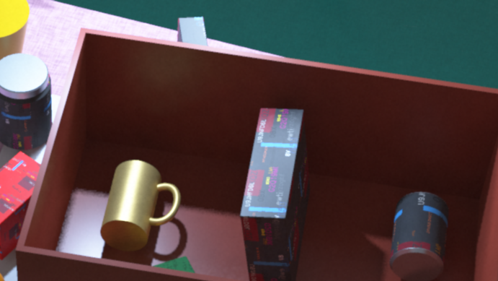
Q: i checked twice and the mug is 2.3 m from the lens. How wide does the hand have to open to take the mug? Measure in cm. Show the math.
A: Distance = 230.0 cm (given)
Endpoints: (108, 200), (173, 216)
Size in the image = sqrt((173 - 108)^2 + (216 - 200)^2) = 67 px
Focal length: about 1660 px
True size = distance * size in the image / focal length = 230.0 * 67 / 1660 = 9.3 cm
